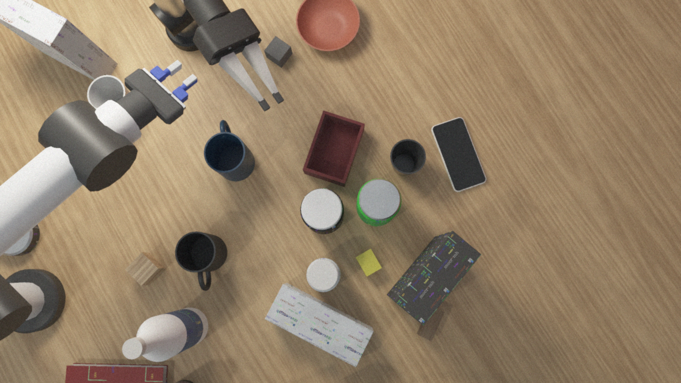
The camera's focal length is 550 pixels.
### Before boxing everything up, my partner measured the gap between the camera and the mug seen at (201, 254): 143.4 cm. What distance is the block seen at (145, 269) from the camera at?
137.8 cm

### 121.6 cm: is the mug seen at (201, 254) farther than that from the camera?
yes

